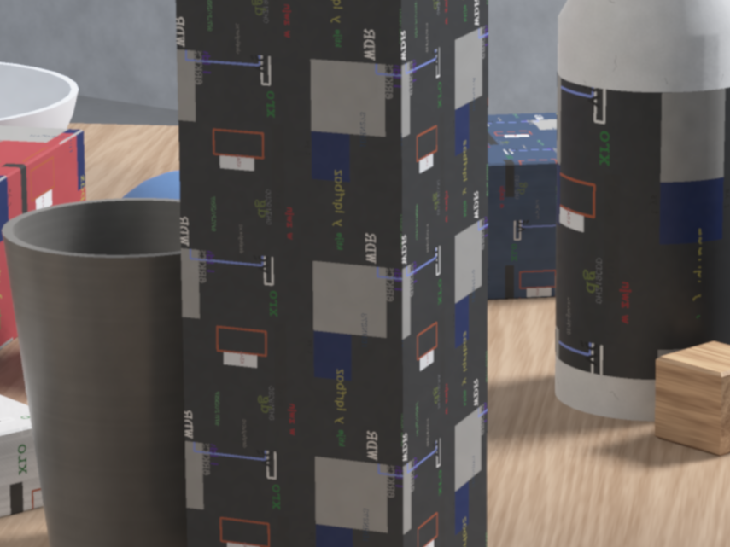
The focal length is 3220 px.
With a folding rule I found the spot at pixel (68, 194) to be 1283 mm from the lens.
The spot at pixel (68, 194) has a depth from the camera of 1283 mm.
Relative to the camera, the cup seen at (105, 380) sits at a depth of 952 mm.
